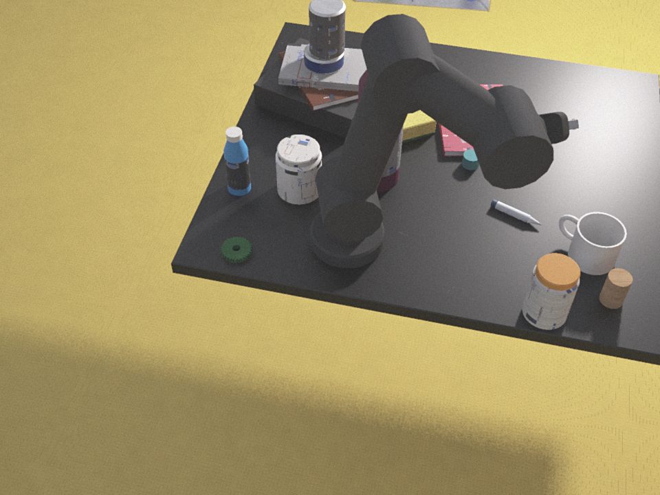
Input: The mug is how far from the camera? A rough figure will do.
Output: Approx. 5 ft
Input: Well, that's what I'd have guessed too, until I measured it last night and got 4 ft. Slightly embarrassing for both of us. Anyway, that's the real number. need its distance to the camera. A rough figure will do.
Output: 4 ft
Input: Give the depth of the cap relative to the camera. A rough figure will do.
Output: Approx. 4 ft
